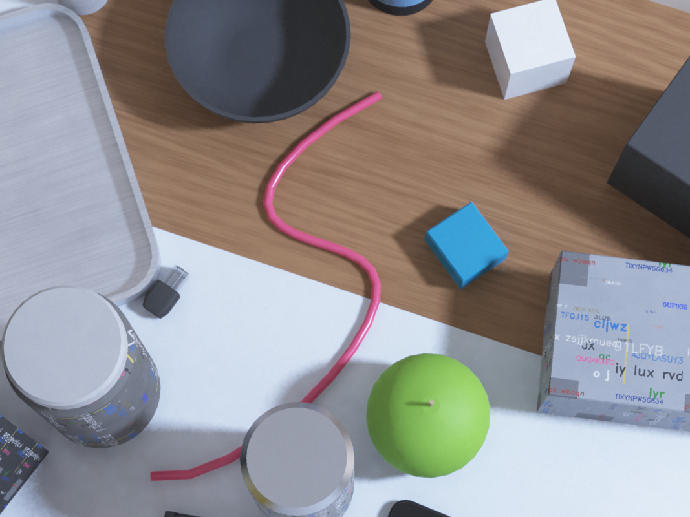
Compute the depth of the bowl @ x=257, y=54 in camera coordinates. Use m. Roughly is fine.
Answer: 1.06 m
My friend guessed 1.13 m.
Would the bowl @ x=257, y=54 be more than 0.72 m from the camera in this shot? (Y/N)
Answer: Y
